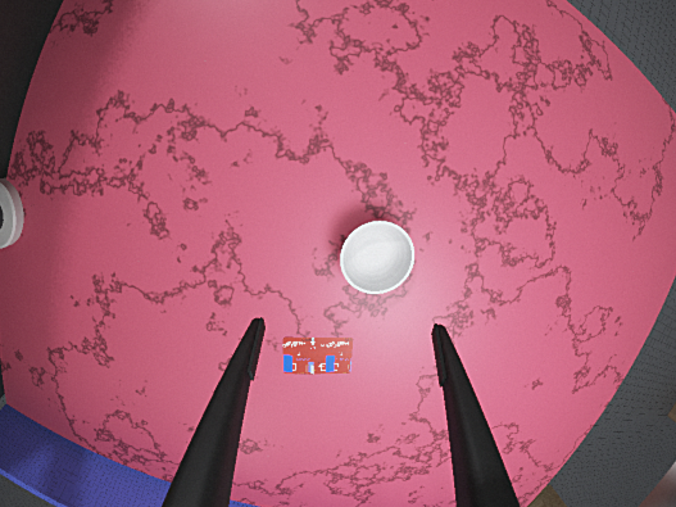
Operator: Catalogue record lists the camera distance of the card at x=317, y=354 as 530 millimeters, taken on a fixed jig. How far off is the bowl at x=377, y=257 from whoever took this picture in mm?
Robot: 493 millimeters
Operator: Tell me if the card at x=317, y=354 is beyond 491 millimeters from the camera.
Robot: yes
